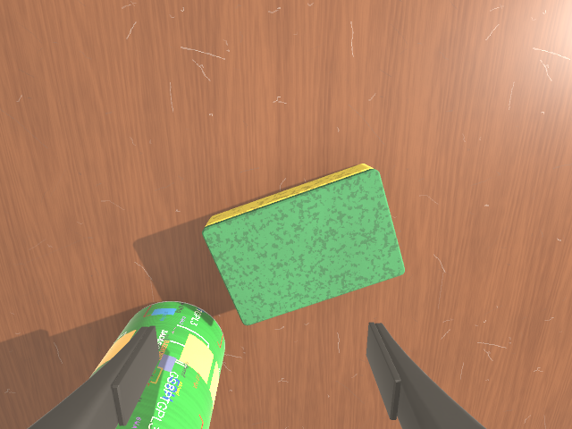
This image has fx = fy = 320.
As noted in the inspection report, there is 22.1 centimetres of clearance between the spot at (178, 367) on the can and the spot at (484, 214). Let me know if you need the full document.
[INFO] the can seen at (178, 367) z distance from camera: 17.8 centimetres
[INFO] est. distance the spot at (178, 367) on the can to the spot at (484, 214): 22.1 centimetres
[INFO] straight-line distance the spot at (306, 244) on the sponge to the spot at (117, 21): 16.7 centimetres
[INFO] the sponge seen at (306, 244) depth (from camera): 19.6 centimetres
